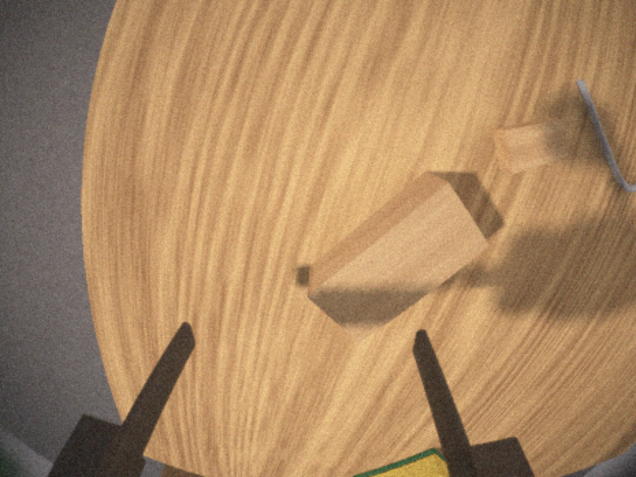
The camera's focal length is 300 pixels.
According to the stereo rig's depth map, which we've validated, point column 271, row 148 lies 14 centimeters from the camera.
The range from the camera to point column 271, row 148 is 14 centimeters.
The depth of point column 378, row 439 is 21.9 centimeters.
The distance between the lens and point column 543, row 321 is 17.1 centimeters.
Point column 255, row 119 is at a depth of 13.5 centimeters.
